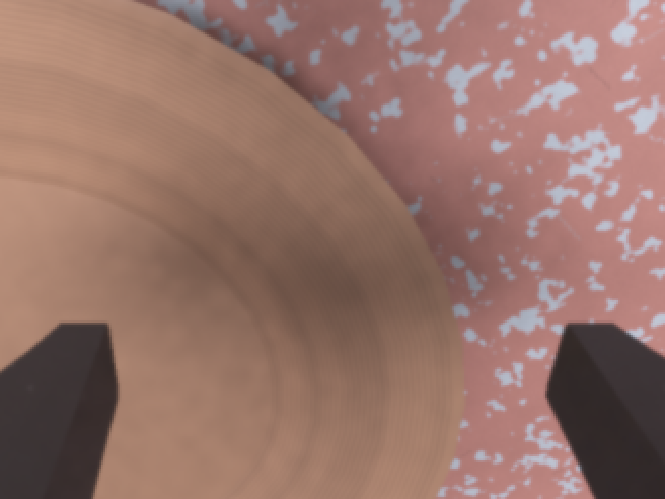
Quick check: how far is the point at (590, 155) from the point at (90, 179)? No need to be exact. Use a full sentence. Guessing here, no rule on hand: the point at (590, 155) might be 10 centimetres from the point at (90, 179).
The straight-line distance between the point at (590, 155) and the point at (90, 179) is 12 centimetres.

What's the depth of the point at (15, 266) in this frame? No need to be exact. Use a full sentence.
The point at (15, 266) sits 17 centimetres from the camera.

